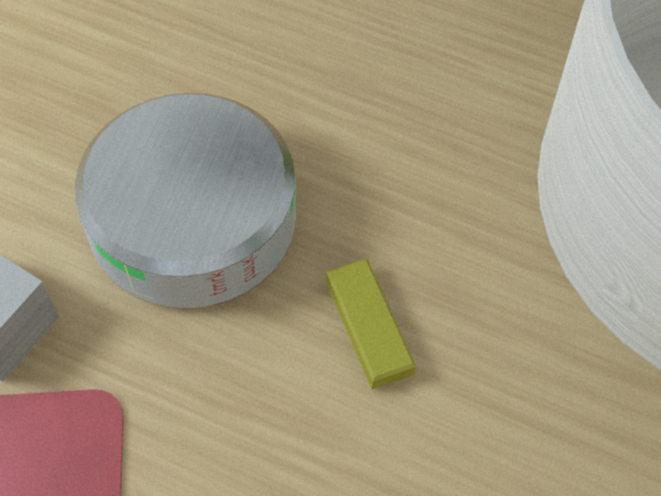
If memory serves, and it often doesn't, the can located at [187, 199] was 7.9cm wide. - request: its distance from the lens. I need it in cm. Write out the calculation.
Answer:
Real size ≈ 8.3 cm
Opposite edges: (75, 200), (295, 200)
Size in pixels = 295 - 75 = 220 px
Focal length ≈ 990 px
Depth = focal length · real size / size in pixels = 990 · 8.3 / 220 = 37.4 cm
